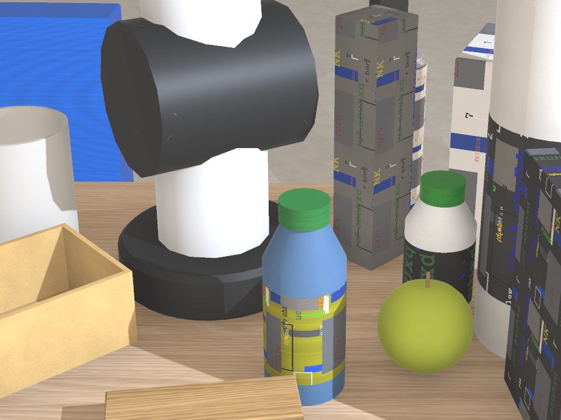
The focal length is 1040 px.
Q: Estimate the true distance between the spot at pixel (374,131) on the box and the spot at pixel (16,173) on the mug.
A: roughly 244 mm
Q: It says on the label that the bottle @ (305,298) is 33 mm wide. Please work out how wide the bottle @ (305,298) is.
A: 33 mm
